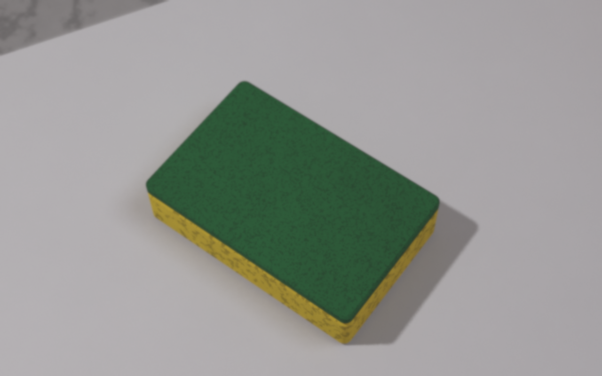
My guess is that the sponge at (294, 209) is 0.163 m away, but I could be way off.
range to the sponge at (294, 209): 0.467 m
